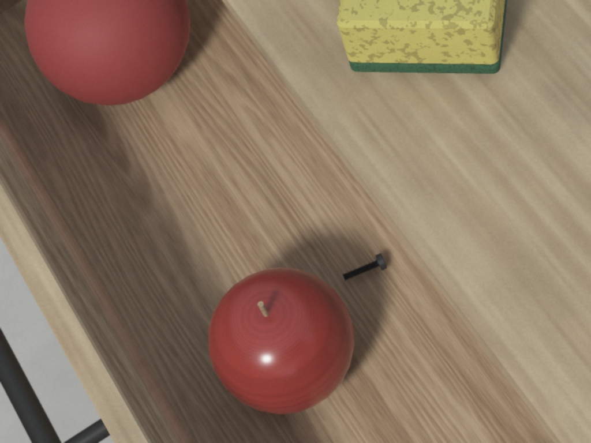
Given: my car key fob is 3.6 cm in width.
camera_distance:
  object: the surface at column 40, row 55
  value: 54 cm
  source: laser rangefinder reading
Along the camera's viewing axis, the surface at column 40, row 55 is 54 cm out.
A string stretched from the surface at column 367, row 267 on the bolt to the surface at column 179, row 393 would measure 8.4 cm.
